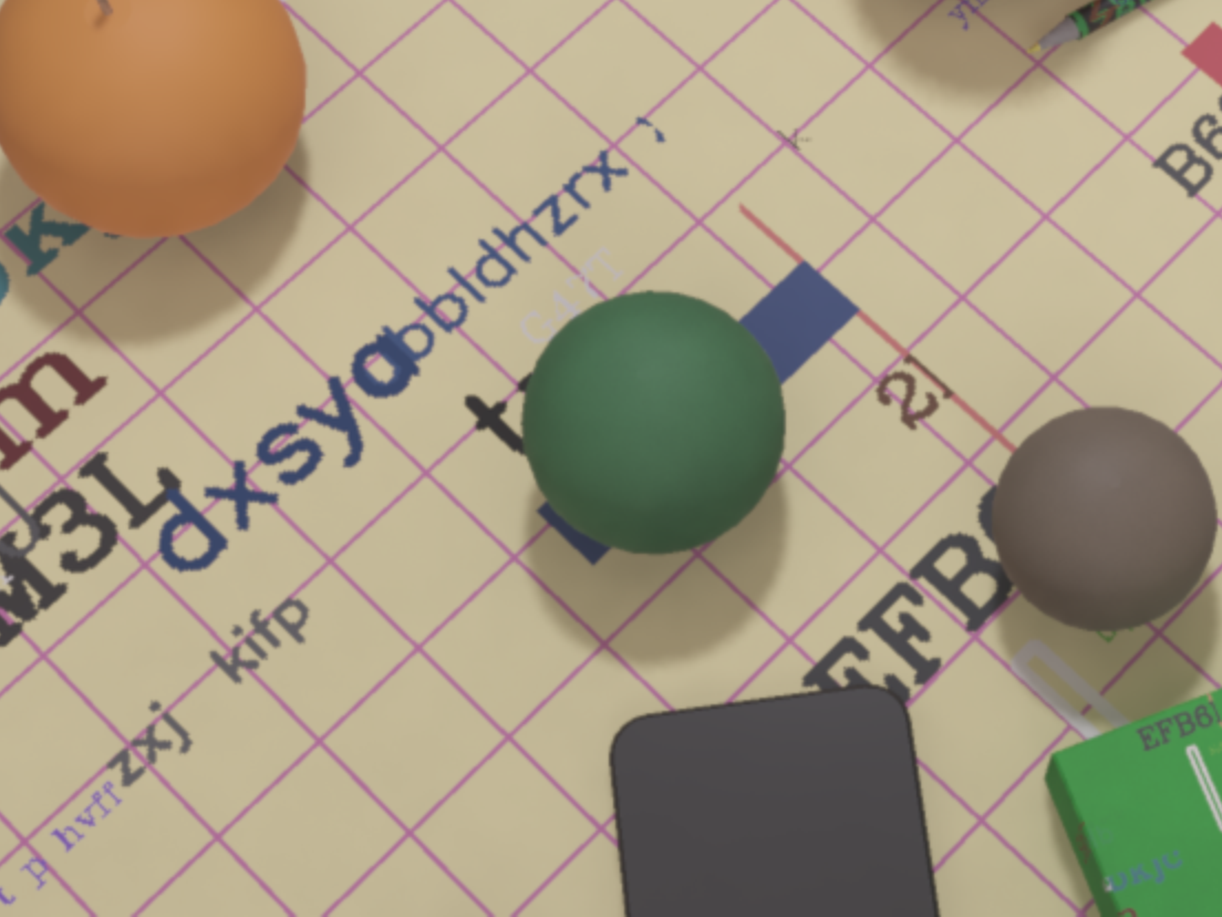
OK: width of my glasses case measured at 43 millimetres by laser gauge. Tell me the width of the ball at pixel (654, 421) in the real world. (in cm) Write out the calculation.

Depth ~ 62.5 cm
Opposite edges: (536, 363), (771, 481)
Size in pixels = sqrt((771 - 536)**2 + (481 - 363)**2) = 263 px
Focal length ~ 2530 px
Physical size = depth * size in pixels / focal length = 62.5 * 263 / 2530 = 6.5 cm
